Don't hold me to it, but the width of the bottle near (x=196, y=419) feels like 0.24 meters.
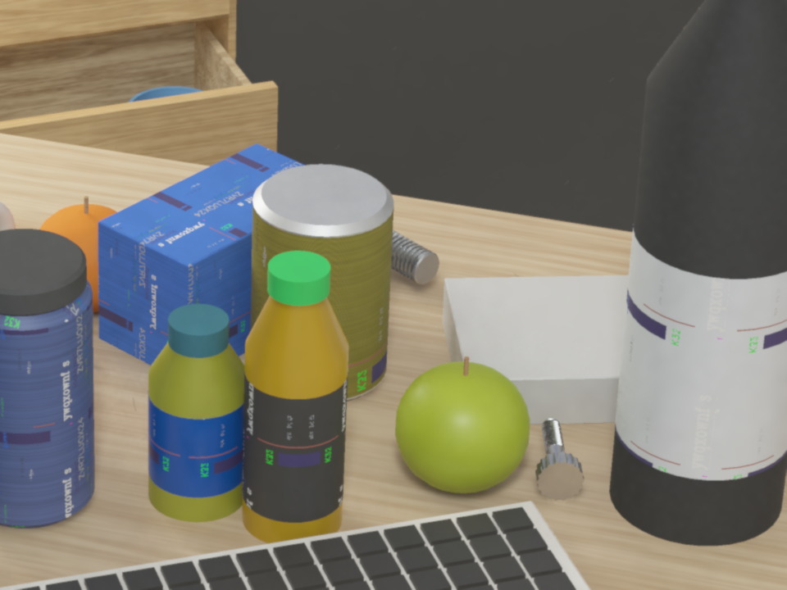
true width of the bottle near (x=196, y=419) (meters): 0.05
